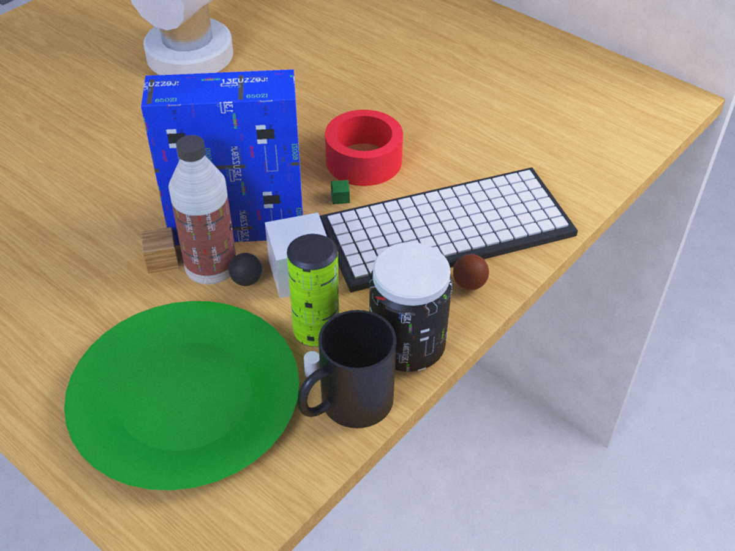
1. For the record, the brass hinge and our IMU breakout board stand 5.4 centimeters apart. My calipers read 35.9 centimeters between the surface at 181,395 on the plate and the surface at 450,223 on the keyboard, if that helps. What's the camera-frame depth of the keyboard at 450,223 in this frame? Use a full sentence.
The z-distance from the camera to the keyboard at 450,223 is 103.4 centimeters.
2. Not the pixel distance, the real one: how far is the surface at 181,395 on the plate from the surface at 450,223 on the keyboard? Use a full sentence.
The direct distance between the surface at 181,395 on the plate and the surface at 450,223 on the keyboard works out to 35.9 centimeters.
